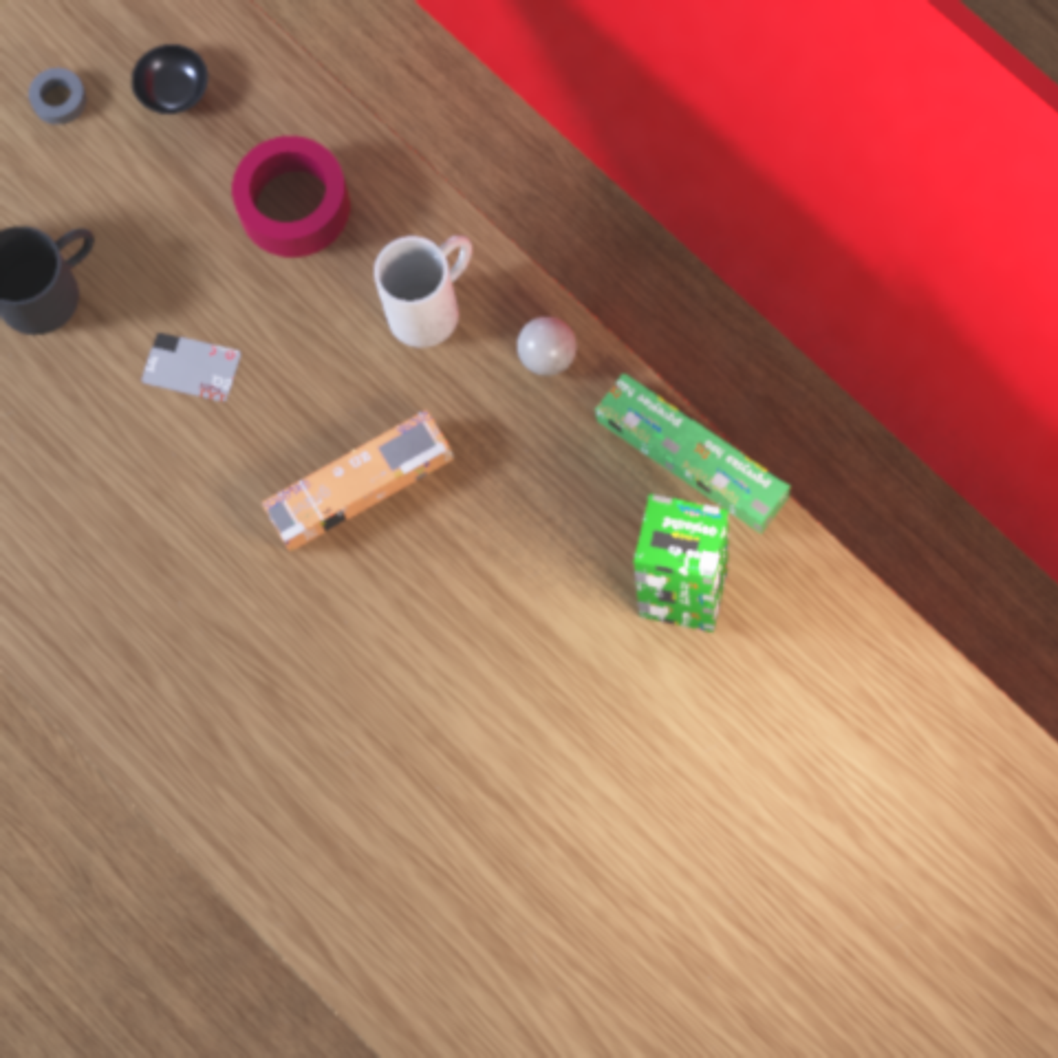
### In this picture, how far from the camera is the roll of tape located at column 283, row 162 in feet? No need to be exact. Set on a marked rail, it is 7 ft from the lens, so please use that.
Depth: 7 ft.

